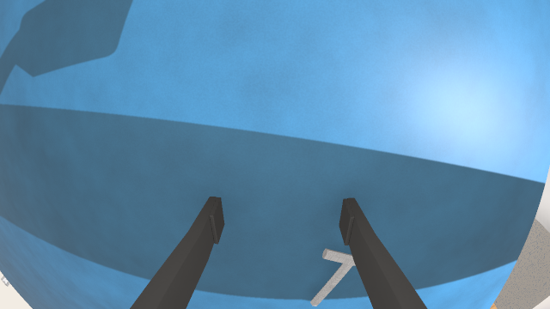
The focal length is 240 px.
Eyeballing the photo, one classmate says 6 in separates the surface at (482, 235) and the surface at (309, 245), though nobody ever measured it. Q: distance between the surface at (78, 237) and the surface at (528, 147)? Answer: 14 in
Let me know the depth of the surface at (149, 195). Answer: 5 in
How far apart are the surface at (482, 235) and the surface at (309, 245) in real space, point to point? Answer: 5 in
